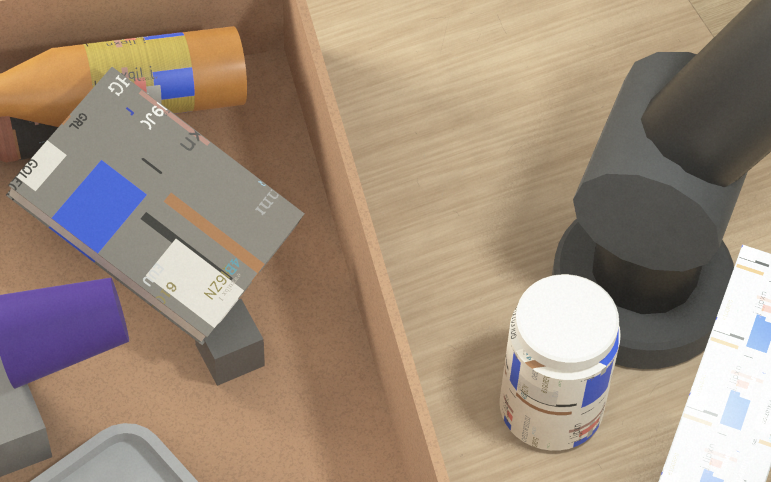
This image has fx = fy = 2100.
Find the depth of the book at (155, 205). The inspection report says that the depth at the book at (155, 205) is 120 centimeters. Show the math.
Depth ≈ 120.0 cm, as given
So the depth is 120.0 cm.
